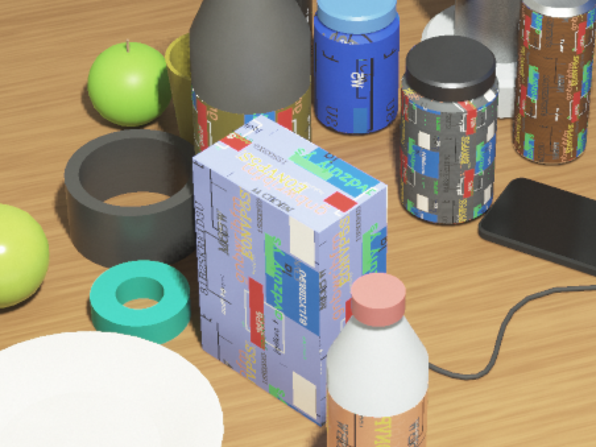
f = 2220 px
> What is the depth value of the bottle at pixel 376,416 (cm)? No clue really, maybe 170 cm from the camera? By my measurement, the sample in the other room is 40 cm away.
124 cm
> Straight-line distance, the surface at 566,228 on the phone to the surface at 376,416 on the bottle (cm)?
32 cm
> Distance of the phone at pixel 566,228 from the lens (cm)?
151 cm
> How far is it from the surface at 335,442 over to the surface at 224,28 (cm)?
27 cm
